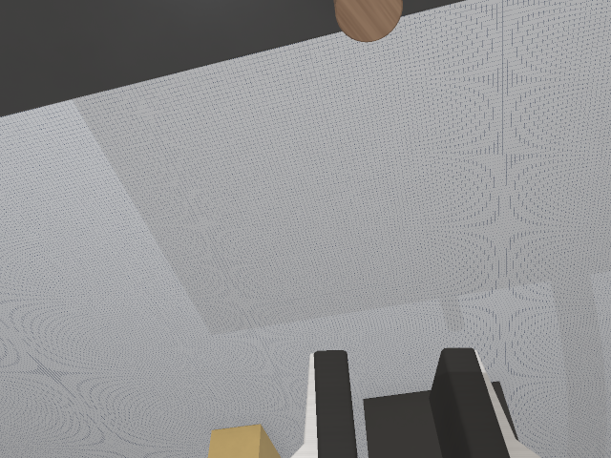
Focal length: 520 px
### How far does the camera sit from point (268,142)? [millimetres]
approx. 1424 mm

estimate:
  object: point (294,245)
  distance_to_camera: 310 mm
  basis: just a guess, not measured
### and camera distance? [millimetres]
approx. 1677 mm

